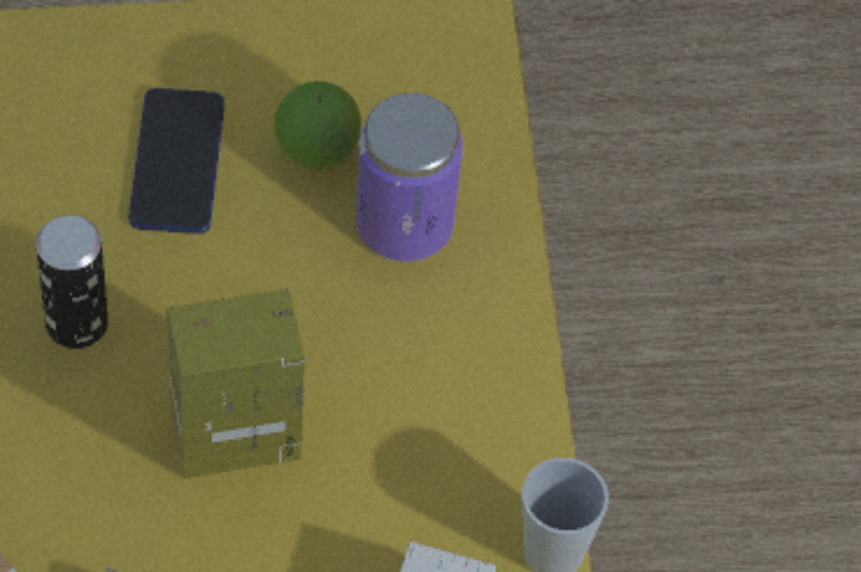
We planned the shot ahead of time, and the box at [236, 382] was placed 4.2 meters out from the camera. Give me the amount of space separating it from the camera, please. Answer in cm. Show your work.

Depth = 420.0 cm (your figure)
Answer: 420.0 cm
